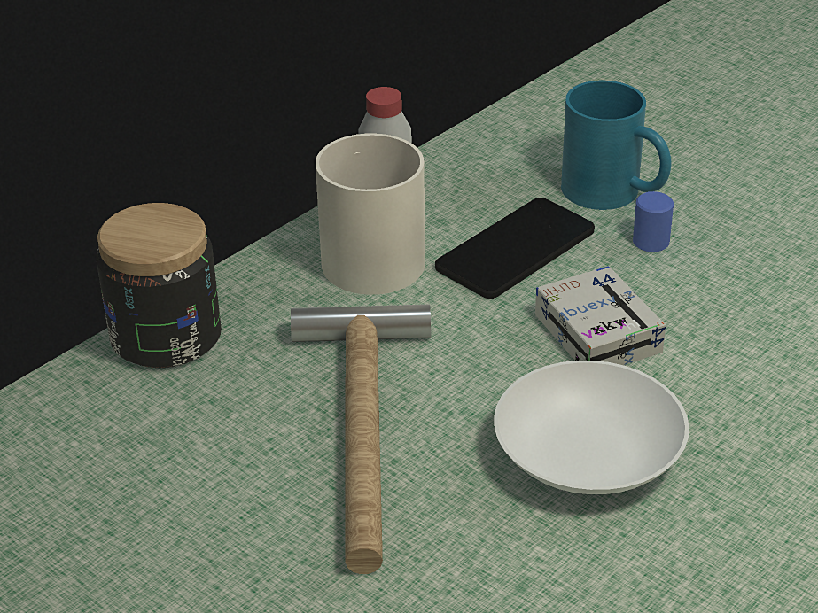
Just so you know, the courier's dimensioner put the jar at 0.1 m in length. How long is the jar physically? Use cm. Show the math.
Actual span ≈ 10.0 cm (as stated)
Answer: 10.0 cm
